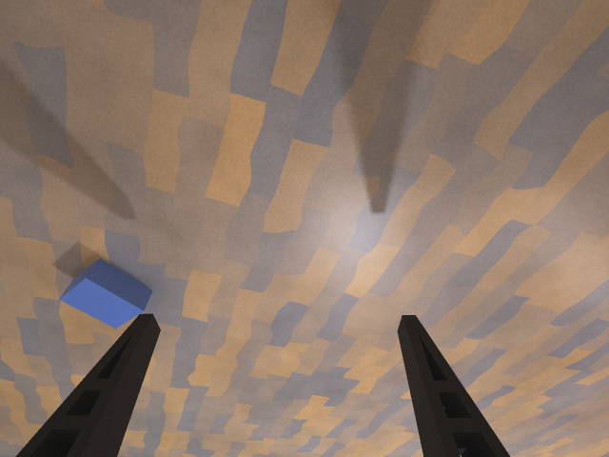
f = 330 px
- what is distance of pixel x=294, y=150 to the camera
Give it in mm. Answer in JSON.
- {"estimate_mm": 112}
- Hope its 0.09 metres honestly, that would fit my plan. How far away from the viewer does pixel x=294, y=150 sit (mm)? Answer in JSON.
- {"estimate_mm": 112}
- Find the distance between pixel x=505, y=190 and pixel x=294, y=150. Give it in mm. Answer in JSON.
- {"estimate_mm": 81}
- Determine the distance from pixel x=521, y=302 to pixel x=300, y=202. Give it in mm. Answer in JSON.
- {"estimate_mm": 127}
